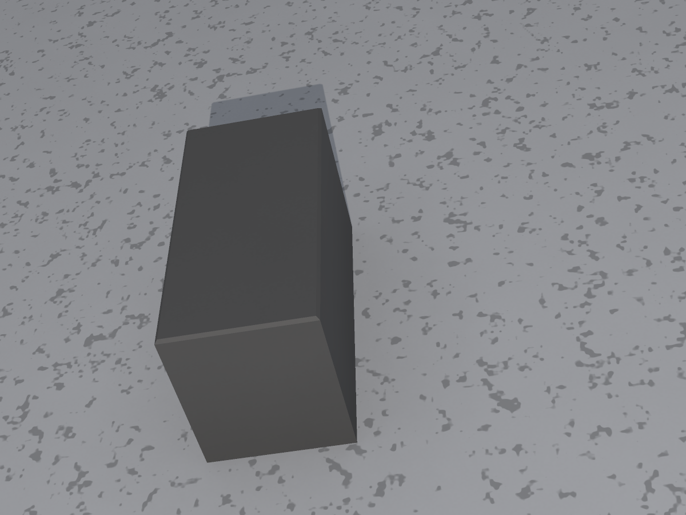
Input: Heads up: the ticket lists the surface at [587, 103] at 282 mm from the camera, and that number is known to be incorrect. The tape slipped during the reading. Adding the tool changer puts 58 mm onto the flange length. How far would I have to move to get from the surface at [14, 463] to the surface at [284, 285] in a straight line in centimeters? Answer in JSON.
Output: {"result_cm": 9.6}
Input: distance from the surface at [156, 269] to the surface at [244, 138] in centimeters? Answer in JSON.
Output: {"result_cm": 6.1}
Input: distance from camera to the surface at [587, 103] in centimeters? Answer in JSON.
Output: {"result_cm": 37.6}
